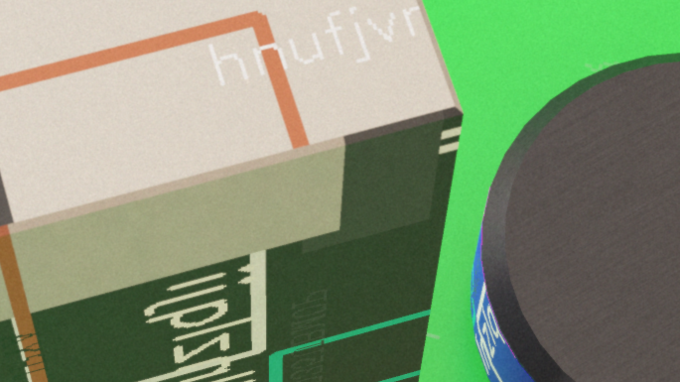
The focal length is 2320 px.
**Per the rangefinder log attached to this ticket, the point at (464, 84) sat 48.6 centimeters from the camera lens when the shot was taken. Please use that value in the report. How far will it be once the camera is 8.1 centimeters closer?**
That would be 40.5 centimeters.

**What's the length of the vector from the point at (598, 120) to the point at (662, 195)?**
Measured in 3D, the distance from the point at (598, 120) to the point at (662, 195) is 1.9 centimeters.

